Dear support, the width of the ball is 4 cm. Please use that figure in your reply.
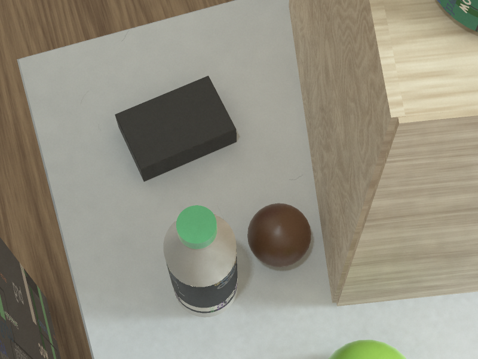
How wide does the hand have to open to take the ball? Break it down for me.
True size ≈ 4.0 cm, as given
Answer: 4.0 cm
